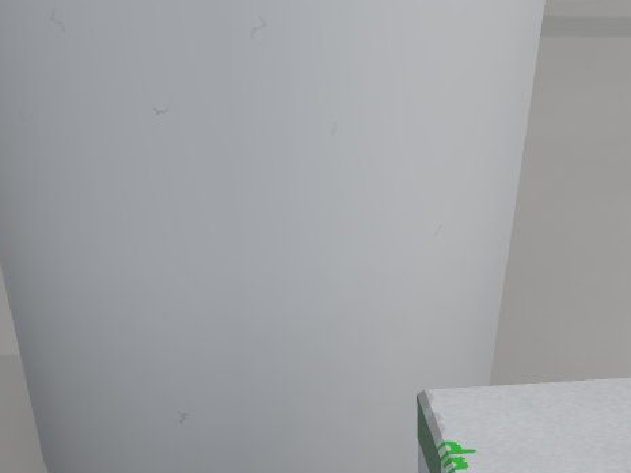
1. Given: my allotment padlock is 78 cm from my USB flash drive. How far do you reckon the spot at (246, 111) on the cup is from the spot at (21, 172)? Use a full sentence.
The Euclidean distance from the spot at (246, 111) on the cup to the spot at (21, 172) measures 3.6 cm.
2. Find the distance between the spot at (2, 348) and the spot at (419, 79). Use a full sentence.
Measured in 3D, the distance from the spot at (2, 348) to the spot at (419, 79) is 11.7 cm.
